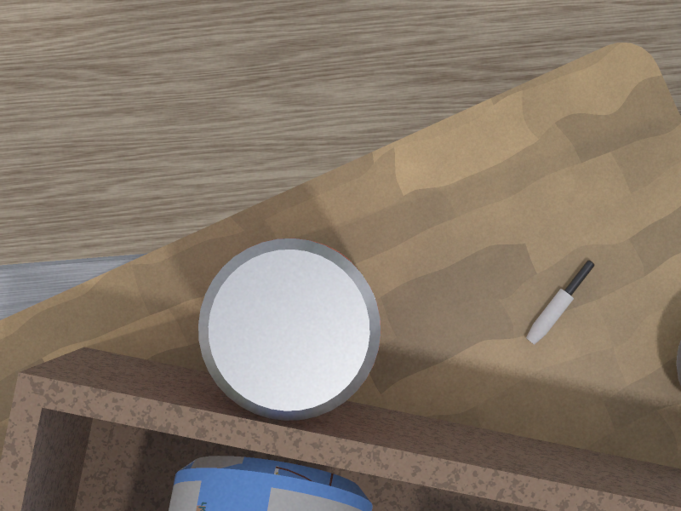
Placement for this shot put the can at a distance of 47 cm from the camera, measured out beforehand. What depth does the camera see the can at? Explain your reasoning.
Distance = 47.0 cm (from the question)
So the depth is 47.0 cm.
